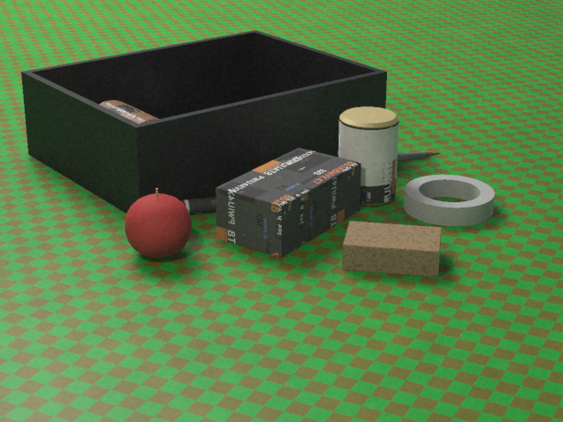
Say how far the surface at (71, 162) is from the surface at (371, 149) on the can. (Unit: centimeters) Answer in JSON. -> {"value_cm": 39.7}
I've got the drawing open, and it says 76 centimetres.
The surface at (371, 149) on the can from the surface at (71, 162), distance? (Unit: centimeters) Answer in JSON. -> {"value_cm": 76}
